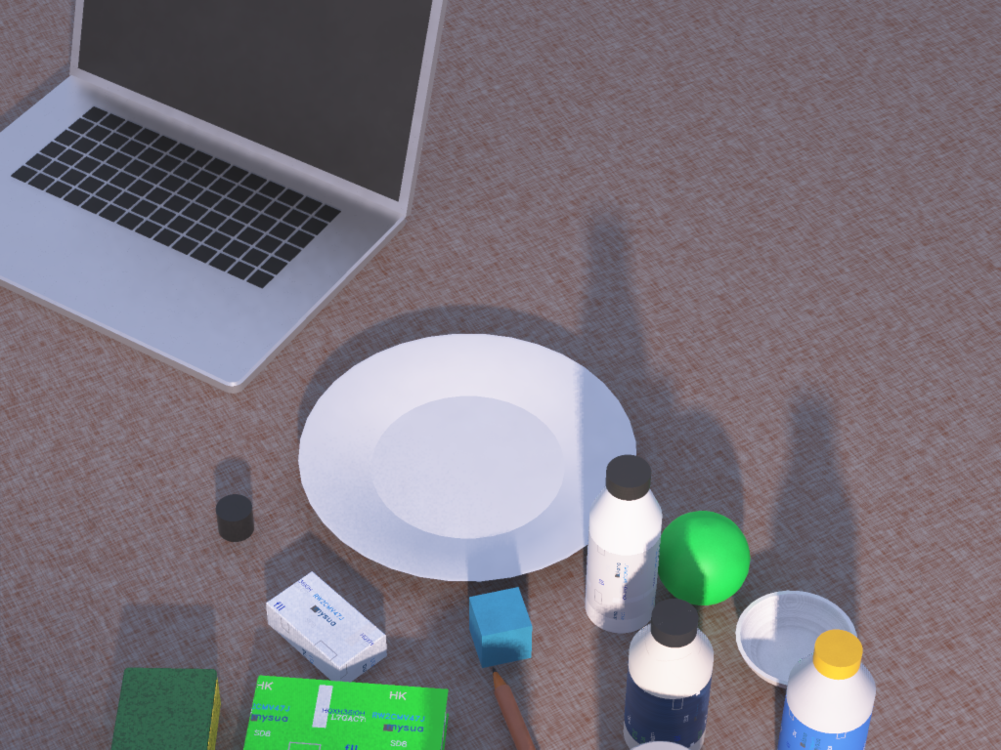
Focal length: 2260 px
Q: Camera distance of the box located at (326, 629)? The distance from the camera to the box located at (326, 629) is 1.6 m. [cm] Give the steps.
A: Depth ≈ 160.0 cm (from the question)
There's nothing to calculate: the depth is 160.0 cm.
